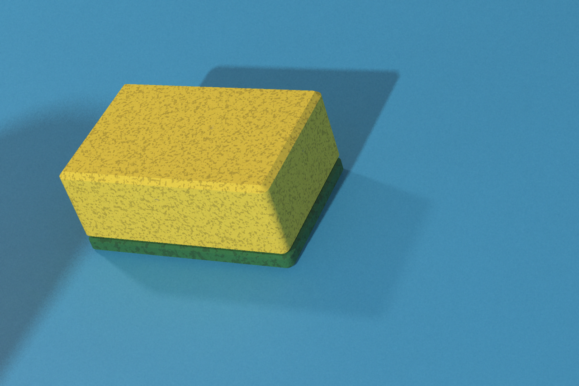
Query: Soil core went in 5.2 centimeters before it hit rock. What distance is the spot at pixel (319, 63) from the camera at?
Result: 58.5 centimeters
